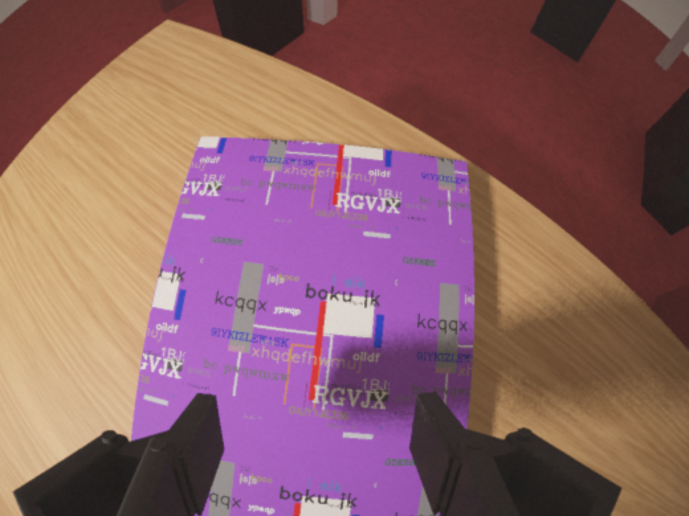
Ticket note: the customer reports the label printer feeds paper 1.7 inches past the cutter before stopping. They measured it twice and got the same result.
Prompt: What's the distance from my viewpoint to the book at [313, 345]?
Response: 6.1 inches

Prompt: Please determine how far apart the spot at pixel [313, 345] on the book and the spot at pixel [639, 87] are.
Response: 105.1 inches

